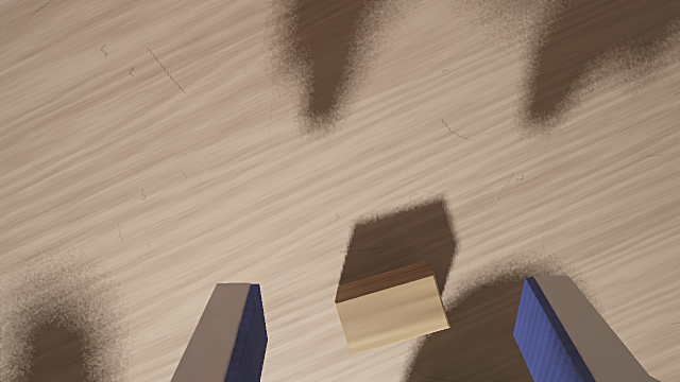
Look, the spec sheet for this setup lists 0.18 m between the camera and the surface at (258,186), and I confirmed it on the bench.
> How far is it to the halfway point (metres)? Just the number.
0.09
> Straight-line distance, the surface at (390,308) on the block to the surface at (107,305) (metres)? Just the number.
0.117
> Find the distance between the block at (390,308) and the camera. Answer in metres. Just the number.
0.154
